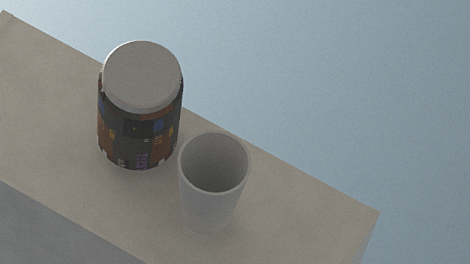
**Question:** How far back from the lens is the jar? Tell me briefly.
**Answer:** About 1.51 m.

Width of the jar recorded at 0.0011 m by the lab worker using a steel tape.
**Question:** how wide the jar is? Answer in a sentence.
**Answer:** That 0.0011 m doesn't fit this picture. I'd estimate 0.08 m.

